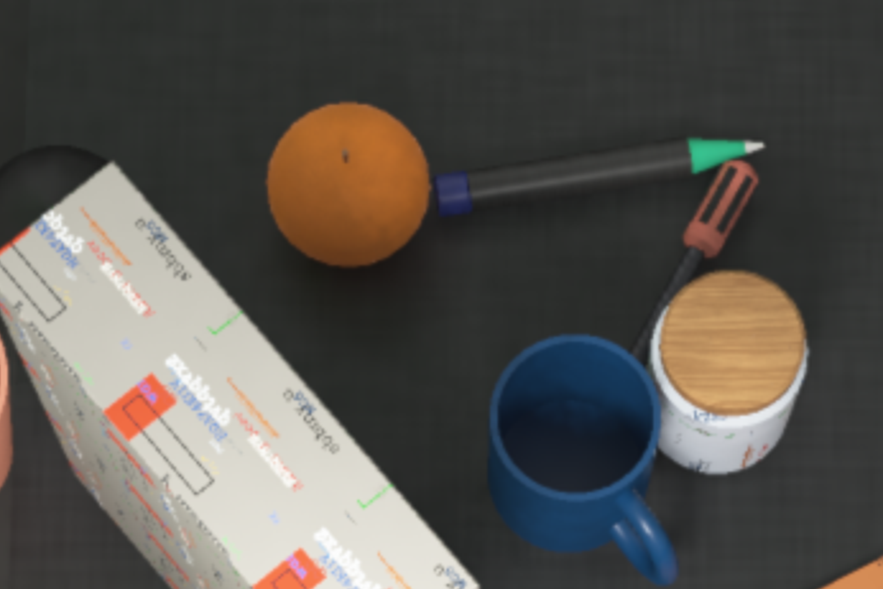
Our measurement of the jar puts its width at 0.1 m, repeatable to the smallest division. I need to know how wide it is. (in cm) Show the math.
Physical span ≈ 10.0 cm (given)
No estimate is needed, so the answer is 10.0 cm.
